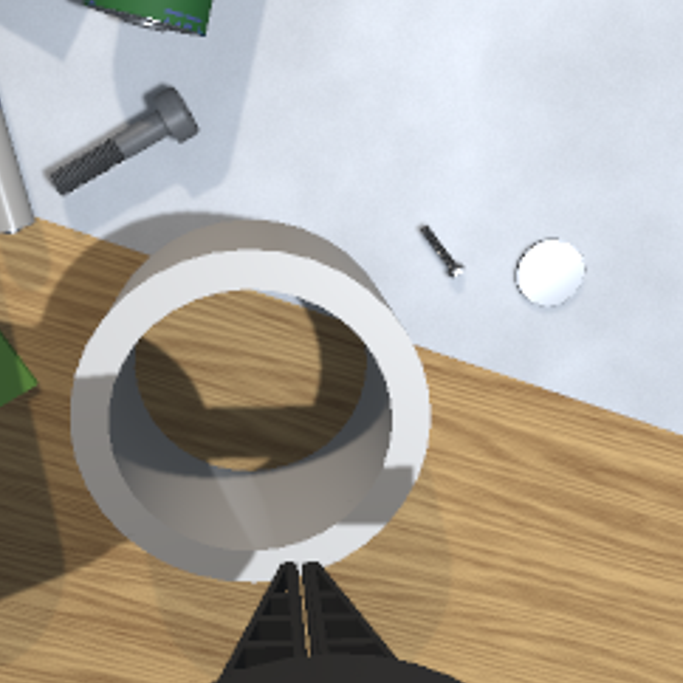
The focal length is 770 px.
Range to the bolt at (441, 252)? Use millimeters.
242mm.

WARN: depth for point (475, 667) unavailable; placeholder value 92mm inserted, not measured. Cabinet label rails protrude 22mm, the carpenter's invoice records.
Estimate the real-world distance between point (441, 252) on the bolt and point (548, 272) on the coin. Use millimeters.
35mm.

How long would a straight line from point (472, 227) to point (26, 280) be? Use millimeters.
141mm.

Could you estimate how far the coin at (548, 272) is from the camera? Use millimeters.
250mm.

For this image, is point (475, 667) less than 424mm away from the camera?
Yes.

